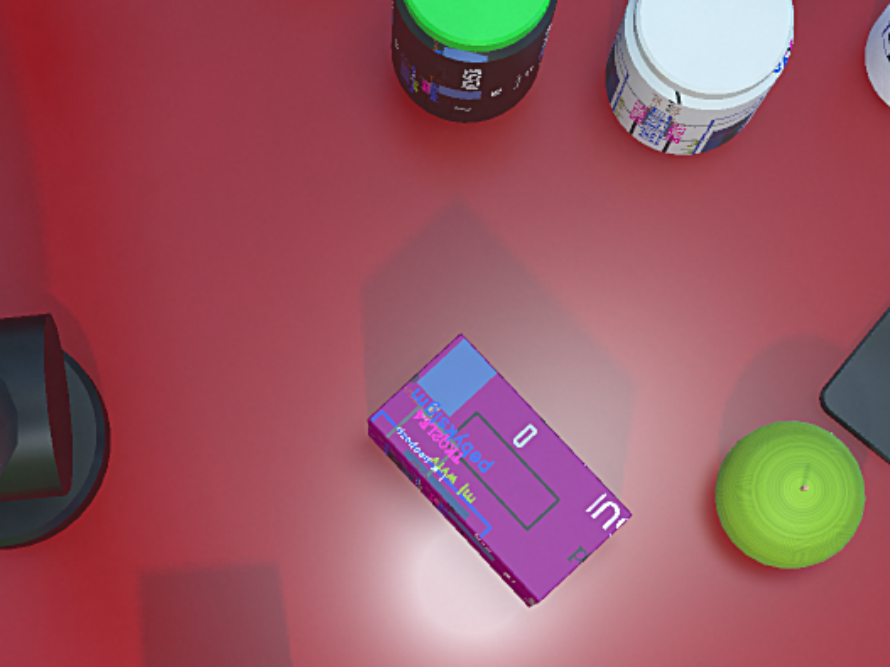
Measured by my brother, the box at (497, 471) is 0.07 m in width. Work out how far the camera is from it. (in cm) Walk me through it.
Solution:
Physical size = 7.0 cm (given)
Endpoints: (446, 517), (545, 424)
Size in pixels = sqrt((545 - 446)^2 + (517 - 424)^2) = 136 px
Focal length: about 2280 px
Depth = focal length * physical size / size in pixels = 2280 * 7.0 / 136 = 117.4 cm
